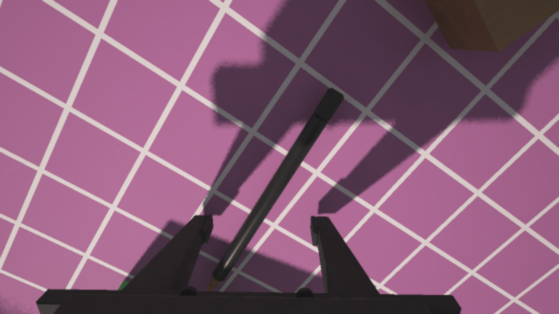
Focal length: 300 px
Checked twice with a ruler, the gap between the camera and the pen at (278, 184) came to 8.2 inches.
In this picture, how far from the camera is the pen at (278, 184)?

The scene depth at the pen at (278, 184) is 8.2 inches.

